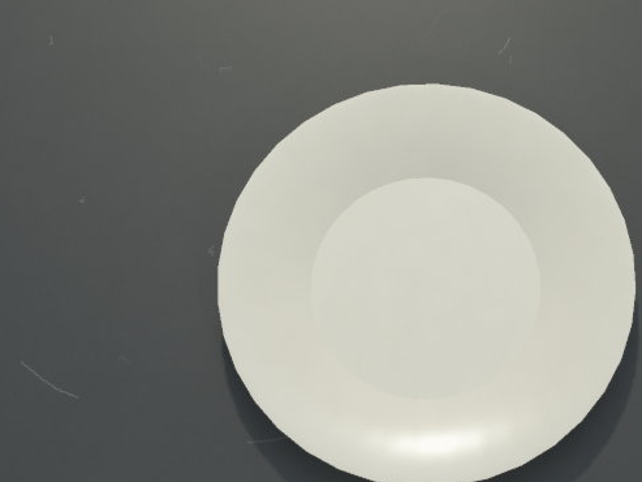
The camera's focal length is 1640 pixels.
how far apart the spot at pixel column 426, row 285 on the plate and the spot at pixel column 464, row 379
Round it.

4cm.

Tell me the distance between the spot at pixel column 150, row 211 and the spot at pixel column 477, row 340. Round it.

13cm.

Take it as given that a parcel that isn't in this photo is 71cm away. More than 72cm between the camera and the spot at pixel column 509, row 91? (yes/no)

No.

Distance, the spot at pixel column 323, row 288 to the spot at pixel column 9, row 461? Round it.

13cm.

